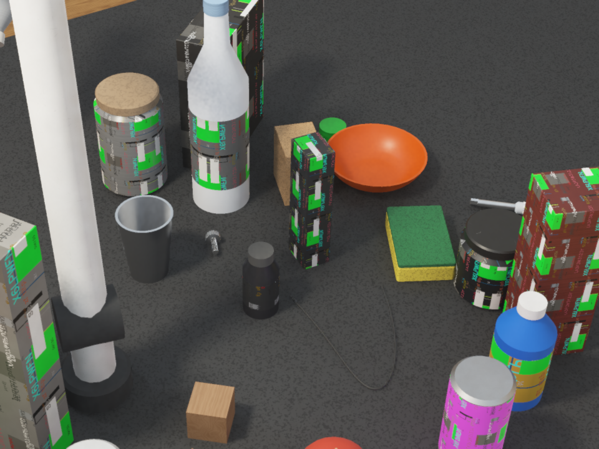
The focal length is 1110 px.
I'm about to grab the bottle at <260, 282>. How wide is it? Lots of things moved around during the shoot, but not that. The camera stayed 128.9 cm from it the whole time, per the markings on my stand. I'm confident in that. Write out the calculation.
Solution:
Depth ≈ 128.9 cm, as given
Endpoints: (242, 280), (279, 280)
Span in pixels = 279 − 242 = 37 px
Real span = depth × span in pixels ÷ focal length = 128.9 × 37 ÷ 1110 = 4.3 cm
